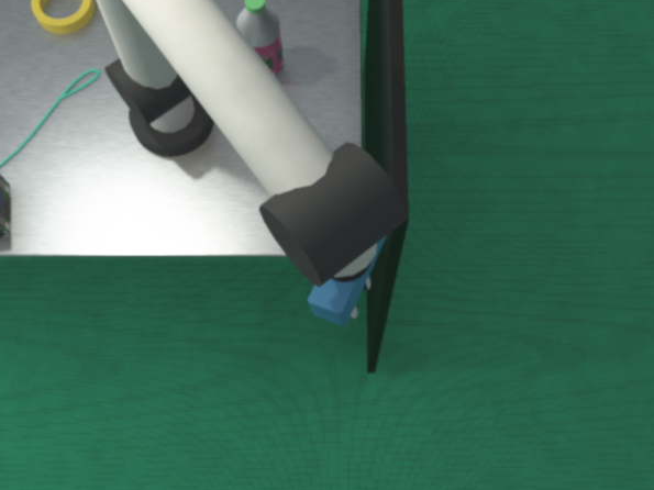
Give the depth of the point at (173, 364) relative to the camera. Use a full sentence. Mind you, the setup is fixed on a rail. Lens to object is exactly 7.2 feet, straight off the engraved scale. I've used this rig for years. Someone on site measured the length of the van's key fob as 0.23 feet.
The point at (173, 364) is at a depth of 7.2 feet.
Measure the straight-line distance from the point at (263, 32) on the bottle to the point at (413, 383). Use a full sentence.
As the crow flies, the point at (263, 32) on the bottle to the point at (413, 383) is 3.8 feet.
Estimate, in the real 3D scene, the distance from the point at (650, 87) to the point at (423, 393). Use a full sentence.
The Euclidean distance from the point at (650, 87) to the point at (423, 393) measures 3.7 feet.
